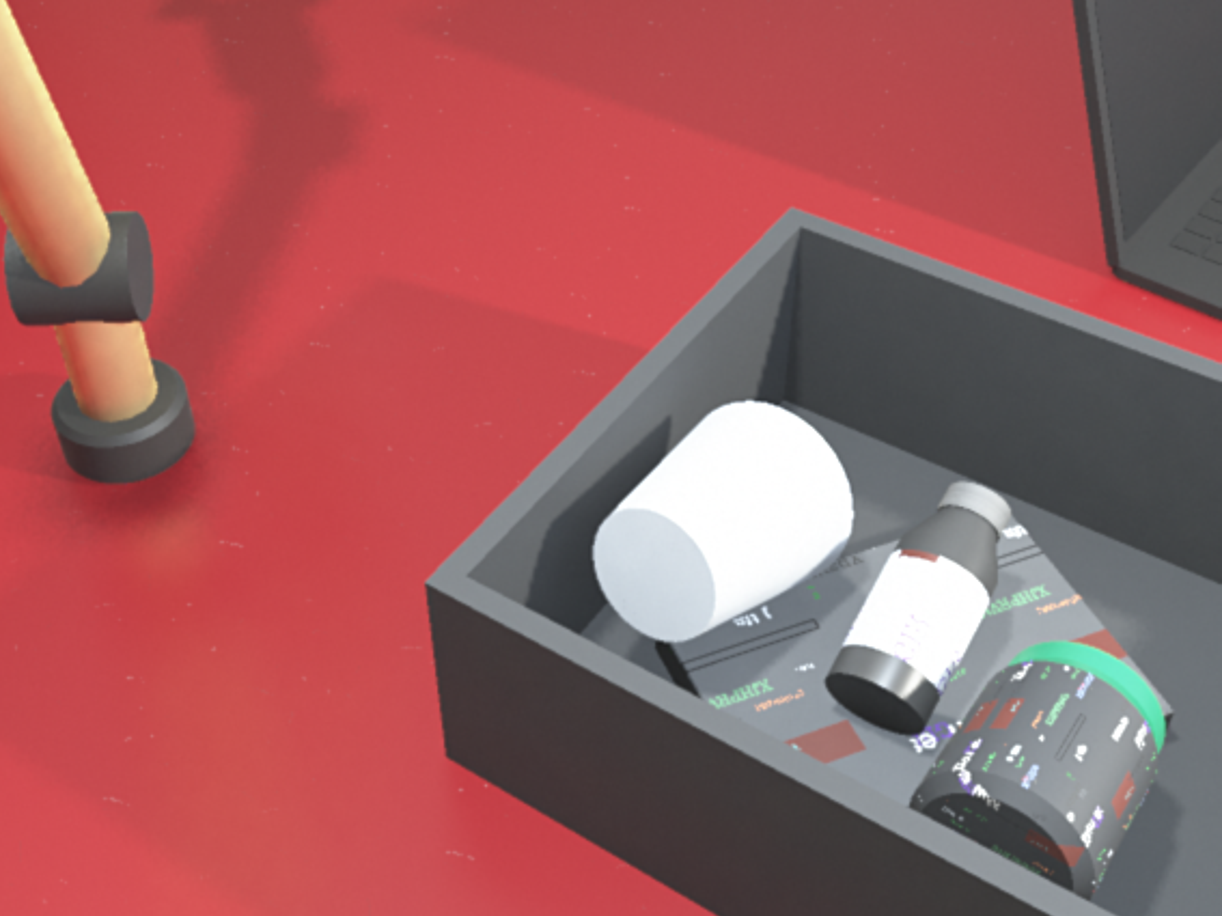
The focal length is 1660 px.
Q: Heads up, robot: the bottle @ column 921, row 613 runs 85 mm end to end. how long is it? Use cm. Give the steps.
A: Actual size = 8.5 cm (your figure)
No estimate is needed, so the answer is 8.5 cm.
